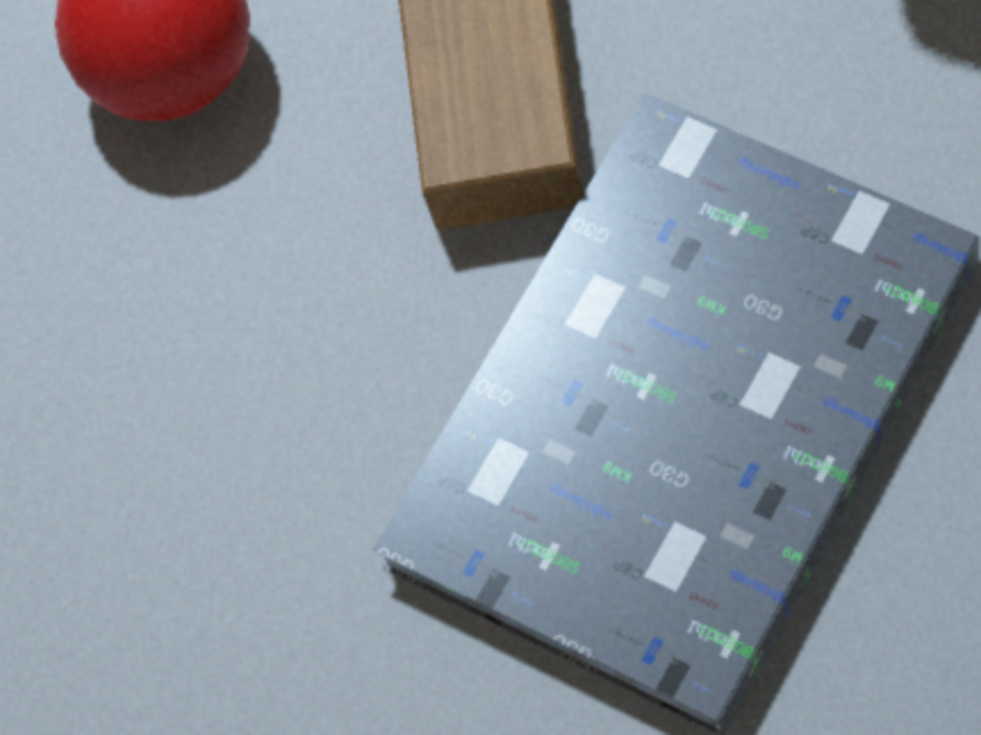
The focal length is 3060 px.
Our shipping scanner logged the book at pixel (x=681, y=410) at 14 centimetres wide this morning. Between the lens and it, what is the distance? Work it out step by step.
Physical size ≈ 14.0 cm (as stated)
Opposite edges: (512, 312), (852, 493)
Size in the image = sqrt((852 - 512)^2 + (493 - 312)^2) = 385 px
Depth = focal length * physical size / size in the image = 3060 * 14.0 / 385 = 111.3 cm
